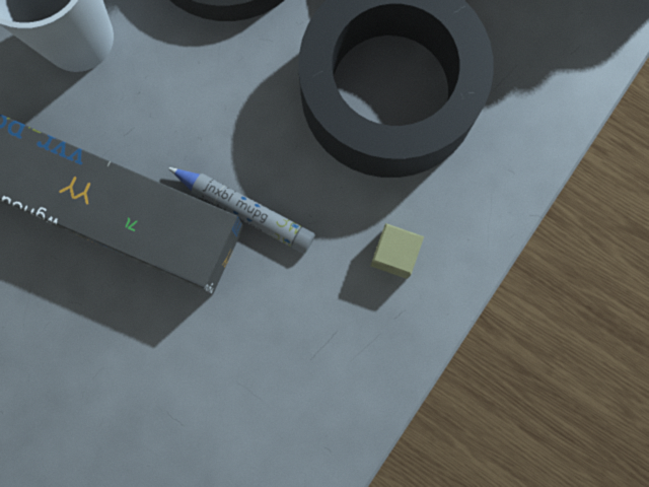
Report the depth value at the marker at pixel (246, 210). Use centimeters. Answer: 51.3 centimeters.
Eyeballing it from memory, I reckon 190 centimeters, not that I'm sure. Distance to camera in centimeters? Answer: 51.3 centimeters.
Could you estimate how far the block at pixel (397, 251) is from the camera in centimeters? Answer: 49.8 centimeters.
